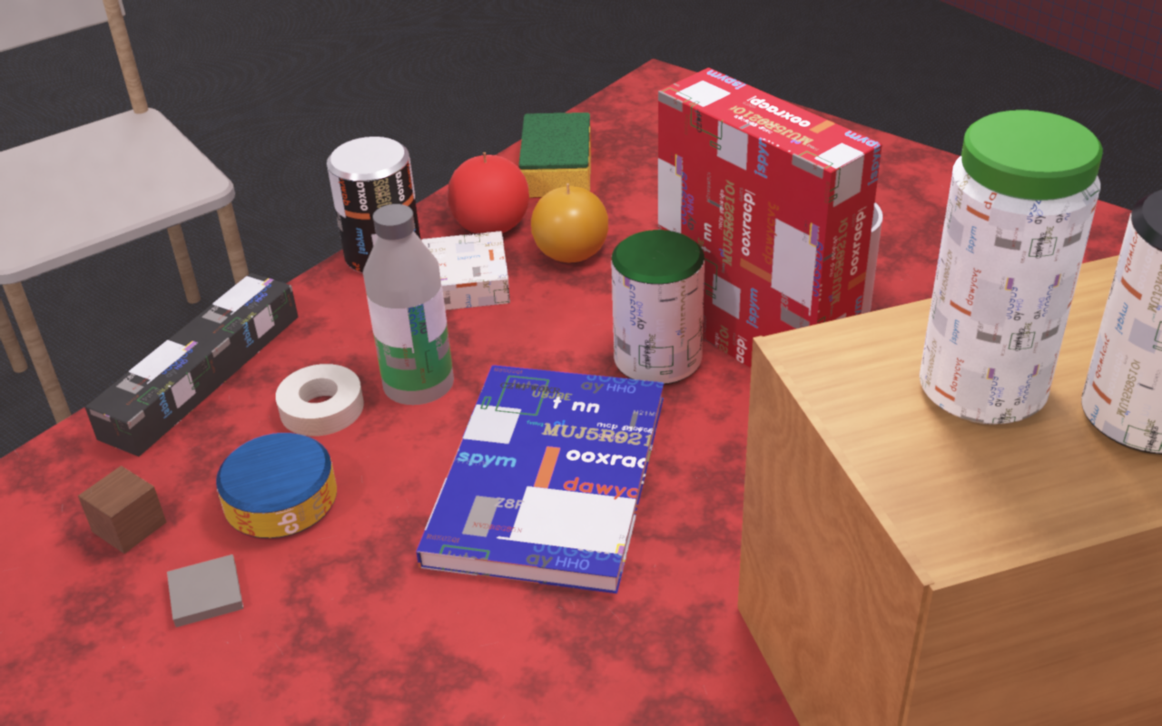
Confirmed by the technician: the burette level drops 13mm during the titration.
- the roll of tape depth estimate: 1029mm
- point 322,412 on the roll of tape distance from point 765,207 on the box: 383mm
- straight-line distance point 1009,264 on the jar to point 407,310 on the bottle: 520mm
